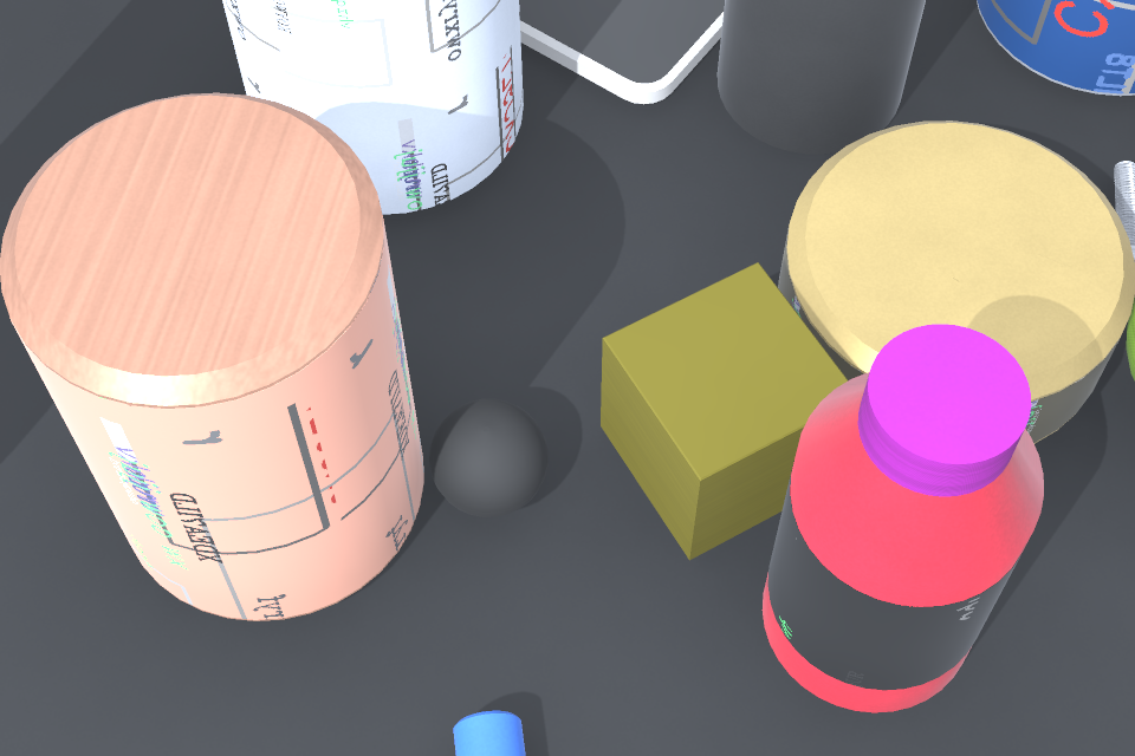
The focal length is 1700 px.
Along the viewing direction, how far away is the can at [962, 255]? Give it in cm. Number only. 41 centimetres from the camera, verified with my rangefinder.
41
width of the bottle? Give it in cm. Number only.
4.7
